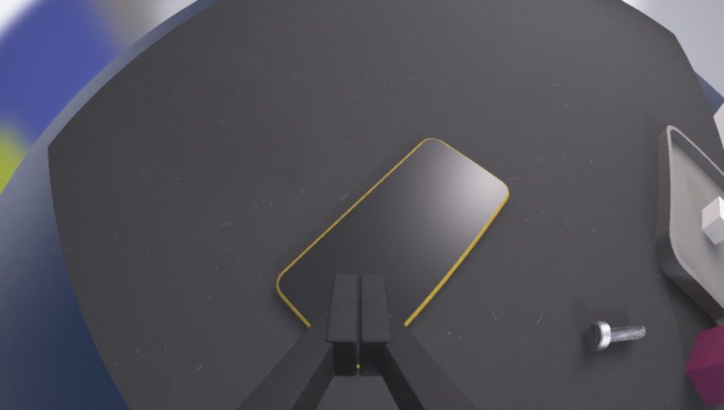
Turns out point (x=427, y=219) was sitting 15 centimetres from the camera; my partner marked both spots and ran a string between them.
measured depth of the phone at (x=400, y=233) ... 15 centimetres.
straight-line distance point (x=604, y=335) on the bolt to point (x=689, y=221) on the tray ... 16 centimetres.
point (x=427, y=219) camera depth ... 15 centimetres.
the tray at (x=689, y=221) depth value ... 13 centimetres.
